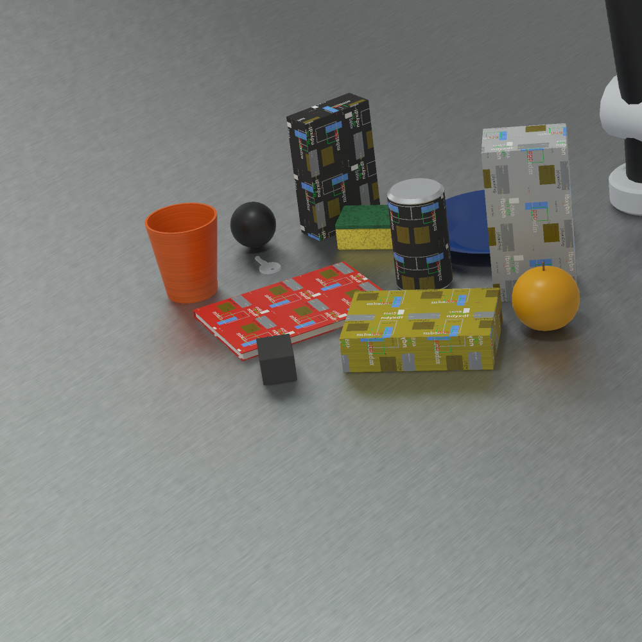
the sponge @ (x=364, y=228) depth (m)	2.61
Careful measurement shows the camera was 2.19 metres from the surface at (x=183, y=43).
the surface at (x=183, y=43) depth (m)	2.19
